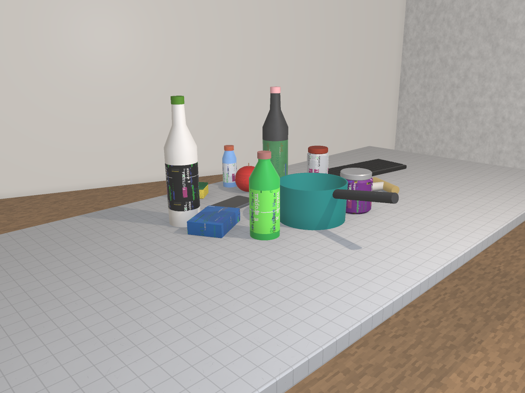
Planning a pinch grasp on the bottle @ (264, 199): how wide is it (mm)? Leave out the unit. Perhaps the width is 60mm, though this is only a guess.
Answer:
66
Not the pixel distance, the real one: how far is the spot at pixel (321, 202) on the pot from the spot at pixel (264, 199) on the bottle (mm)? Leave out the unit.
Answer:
144
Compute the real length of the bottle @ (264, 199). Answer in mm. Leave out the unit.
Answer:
195
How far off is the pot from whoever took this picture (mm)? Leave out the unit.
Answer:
1027
